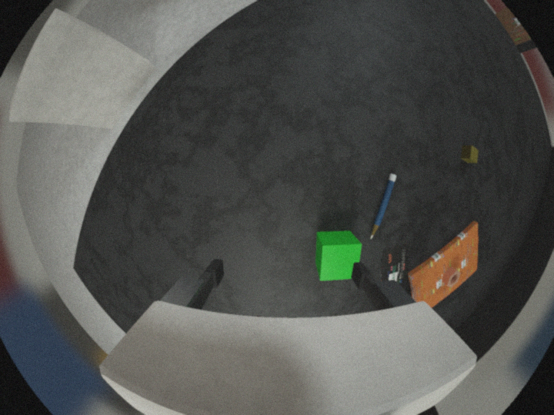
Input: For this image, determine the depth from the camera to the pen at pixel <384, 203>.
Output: 26 cm, roughly.
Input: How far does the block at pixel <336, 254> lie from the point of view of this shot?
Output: Its depth is about 23.6 cm.
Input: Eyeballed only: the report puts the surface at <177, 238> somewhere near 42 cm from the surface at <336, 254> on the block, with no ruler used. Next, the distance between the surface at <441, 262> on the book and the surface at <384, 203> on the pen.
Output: I'd say 20.7 cm.
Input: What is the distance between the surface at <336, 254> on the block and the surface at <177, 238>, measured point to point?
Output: Roughly 26.5 cm.
